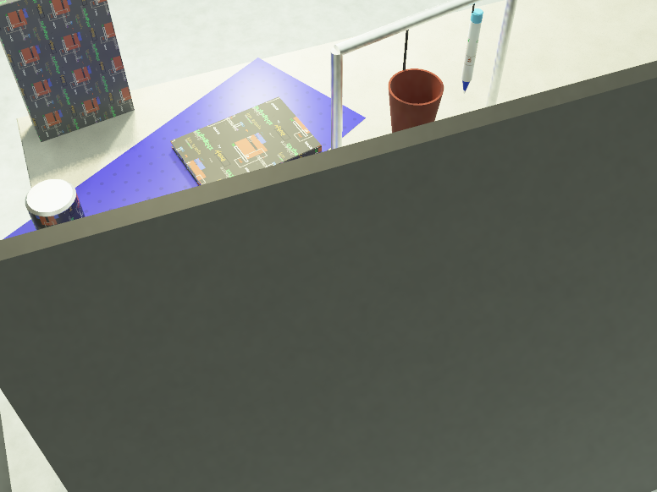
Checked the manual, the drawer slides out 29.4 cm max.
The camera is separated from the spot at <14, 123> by 274.6 cm.
